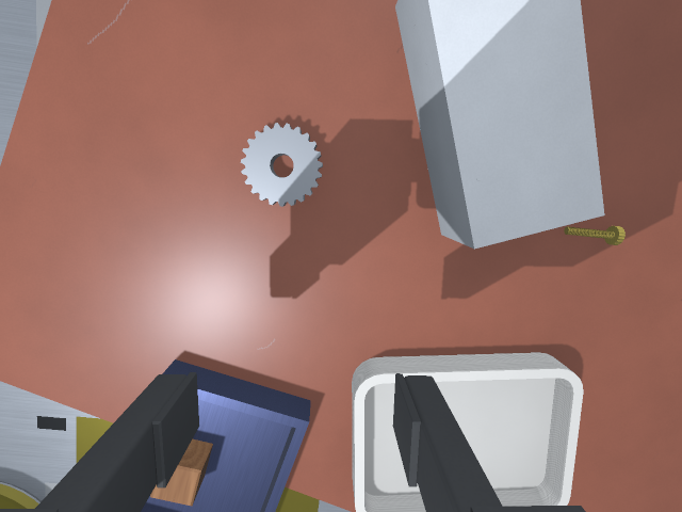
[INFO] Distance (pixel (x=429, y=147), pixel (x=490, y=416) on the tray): 5.9 inches
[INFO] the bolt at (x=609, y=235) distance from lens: 7.2 inches
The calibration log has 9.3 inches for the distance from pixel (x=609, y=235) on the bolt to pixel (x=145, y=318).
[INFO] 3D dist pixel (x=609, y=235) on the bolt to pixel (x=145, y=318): 9.3 inches
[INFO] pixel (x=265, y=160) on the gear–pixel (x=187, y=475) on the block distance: 6.1 inches
